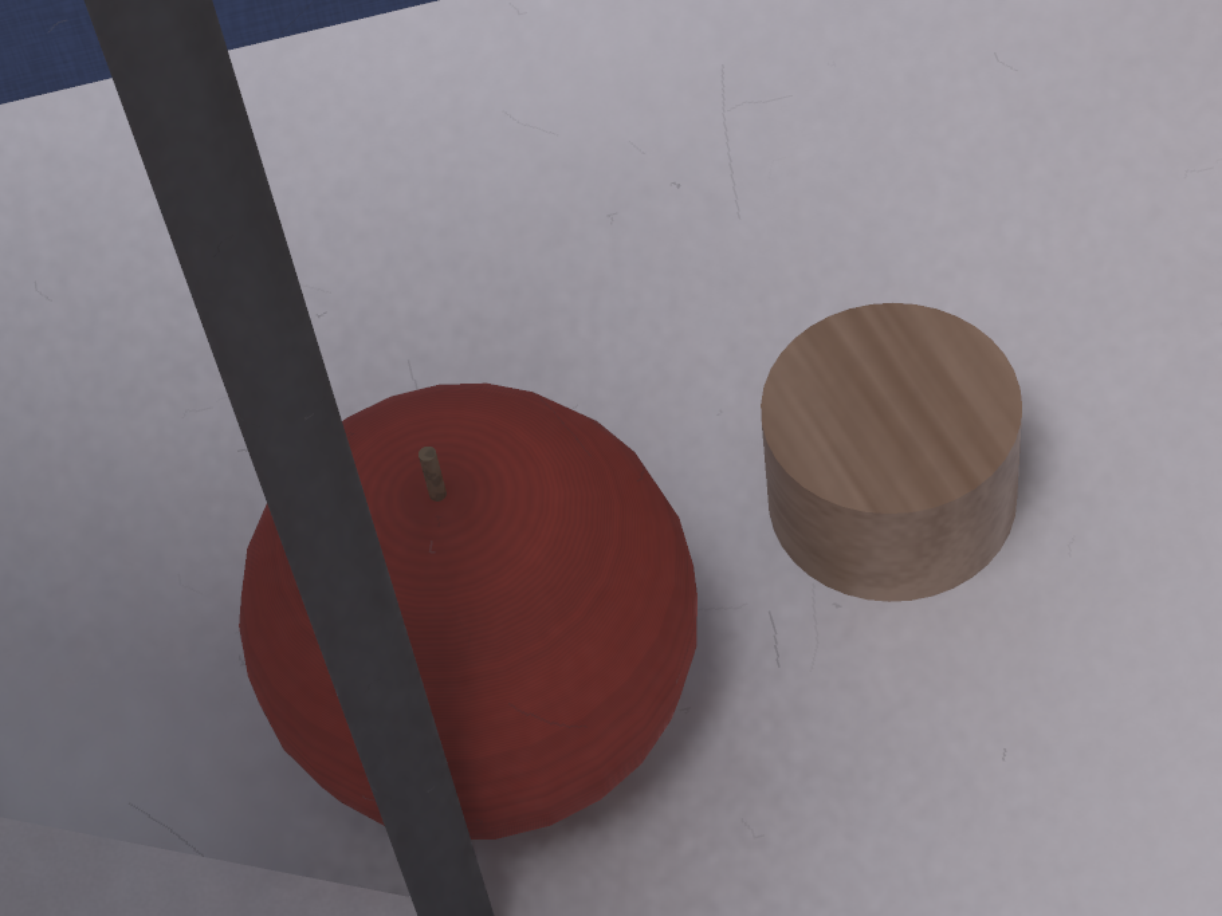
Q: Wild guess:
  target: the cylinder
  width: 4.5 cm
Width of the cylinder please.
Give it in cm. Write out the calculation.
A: Depth ≈ 42.0 cm
Endpoints: (765, 452), (1018, 452)
Span in the image = 1018 - 765 = 253 px
Focal length ≈ 2660 px
True span = depth · span in the image / focal length = 42.0 · 253 / 2660 = 4.0 cm
